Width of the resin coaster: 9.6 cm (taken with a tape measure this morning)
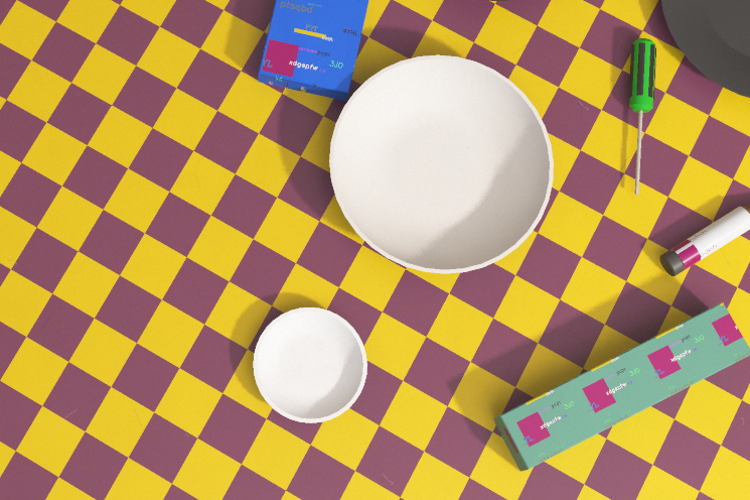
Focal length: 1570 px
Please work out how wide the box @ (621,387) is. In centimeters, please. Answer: about 4.2 cm
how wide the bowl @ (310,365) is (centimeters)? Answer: about 8.5 cm
